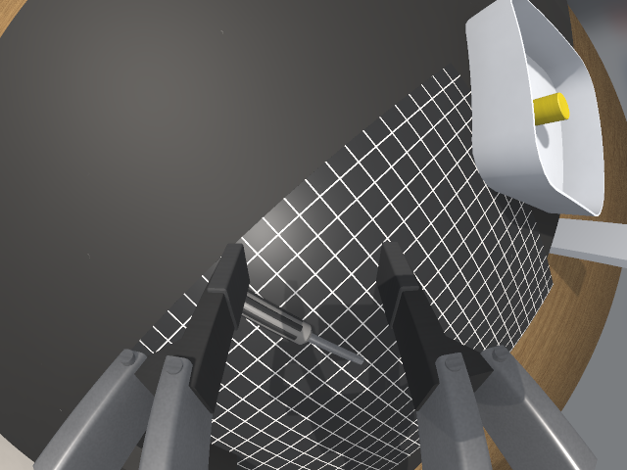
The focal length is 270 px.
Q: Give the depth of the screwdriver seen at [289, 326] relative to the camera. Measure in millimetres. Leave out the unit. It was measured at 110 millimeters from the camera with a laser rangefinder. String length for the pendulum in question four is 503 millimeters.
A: 110
